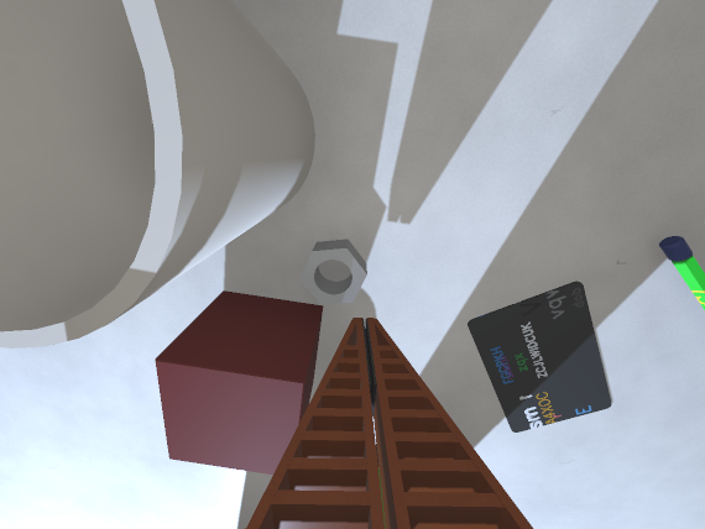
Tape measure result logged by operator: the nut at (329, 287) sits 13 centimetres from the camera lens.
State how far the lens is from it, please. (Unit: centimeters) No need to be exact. The stated value is 13 centimetres.
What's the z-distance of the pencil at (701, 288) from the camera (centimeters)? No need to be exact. The depth is 13 centimetres.
